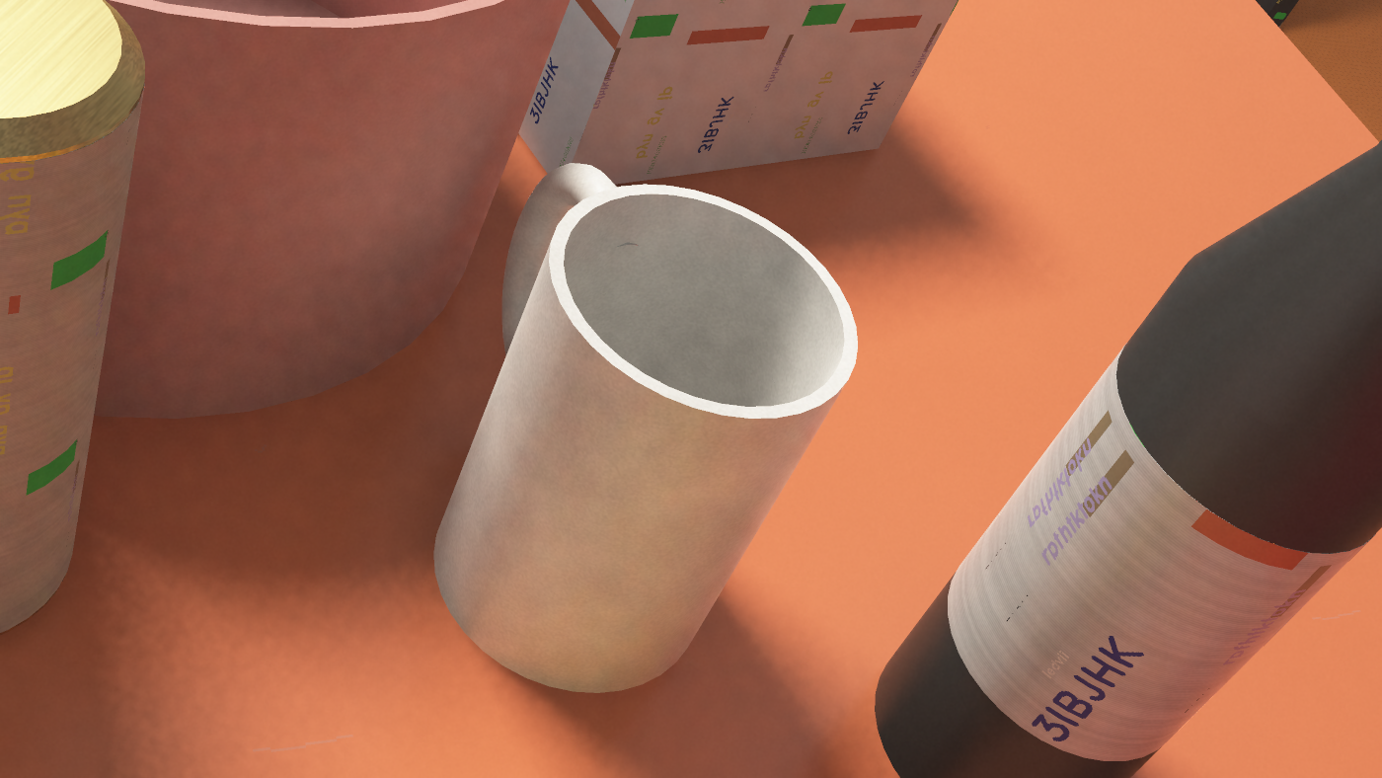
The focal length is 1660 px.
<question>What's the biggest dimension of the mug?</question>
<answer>11.4 centimeters</answer>
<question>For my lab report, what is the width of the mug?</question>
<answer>6.5 centimeters</answer>
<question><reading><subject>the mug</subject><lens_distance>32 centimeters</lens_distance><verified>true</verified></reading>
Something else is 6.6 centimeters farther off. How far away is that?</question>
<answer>38.6 centimeters</answer>
